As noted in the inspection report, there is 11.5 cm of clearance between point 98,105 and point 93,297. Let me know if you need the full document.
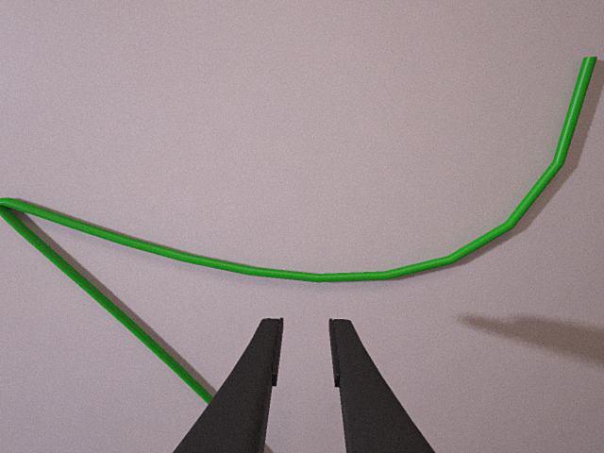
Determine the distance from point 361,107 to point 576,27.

Around 10.8 cm.

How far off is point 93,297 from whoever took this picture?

Around 21.2 cm.

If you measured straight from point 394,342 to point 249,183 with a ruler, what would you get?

Around 14 cm.

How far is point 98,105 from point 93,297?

11.5 cm.

